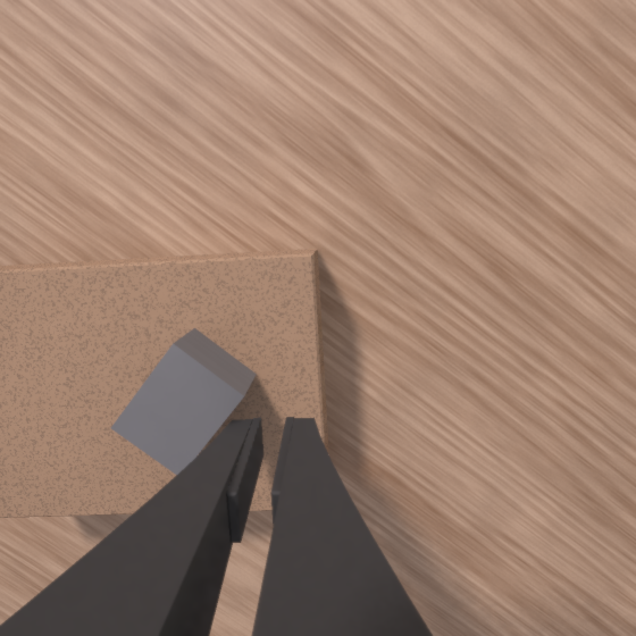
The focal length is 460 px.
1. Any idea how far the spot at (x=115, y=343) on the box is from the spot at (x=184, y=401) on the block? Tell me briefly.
Around 3.6 cm, point to point.
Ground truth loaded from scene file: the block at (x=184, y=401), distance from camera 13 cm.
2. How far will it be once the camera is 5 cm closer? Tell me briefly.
That would be 8 cm.
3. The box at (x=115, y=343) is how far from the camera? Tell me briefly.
14.8 cm from the camera.
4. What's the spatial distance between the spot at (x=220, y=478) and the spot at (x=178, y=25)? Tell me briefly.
I get 15 cm.
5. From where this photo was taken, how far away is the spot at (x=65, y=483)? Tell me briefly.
That's 15.9 cm.
